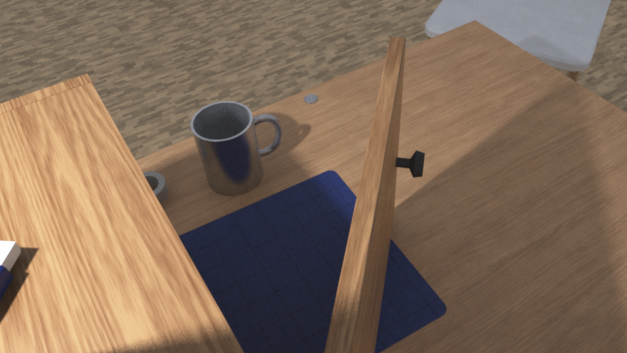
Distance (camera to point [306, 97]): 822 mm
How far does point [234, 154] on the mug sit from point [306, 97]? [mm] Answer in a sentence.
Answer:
It comes to 221 mm.
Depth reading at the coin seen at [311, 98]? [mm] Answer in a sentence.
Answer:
It's 818 mm away.
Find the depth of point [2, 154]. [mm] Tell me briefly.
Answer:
391 mm from the camera.
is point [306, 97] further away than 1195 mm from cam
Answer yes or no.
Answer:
No
